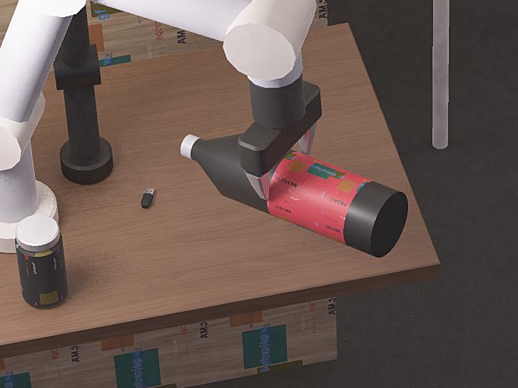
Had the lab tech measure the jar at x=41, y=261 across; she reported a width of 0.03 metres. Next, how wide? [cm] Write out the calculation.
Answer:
Physical size ≈ 3.0 cm (as stated)
There's nothing to calculate: the width is 3.0 cm.
